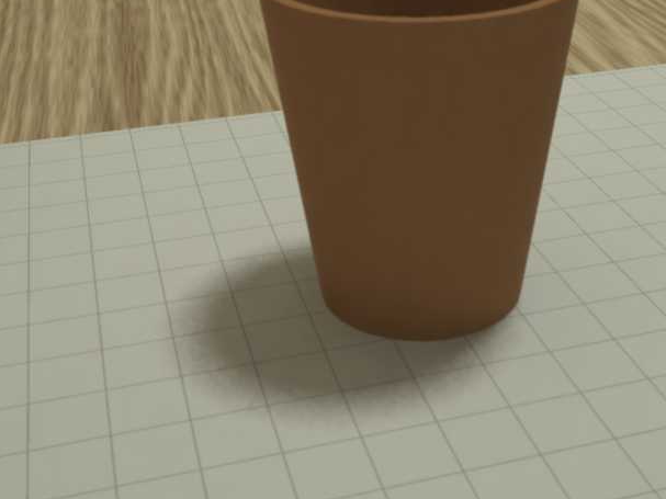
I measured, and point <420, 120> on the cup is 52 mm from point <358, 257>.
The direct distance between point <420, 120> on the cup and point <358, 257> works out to 52 mm.
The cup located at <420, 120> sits 285 mm from the camera.
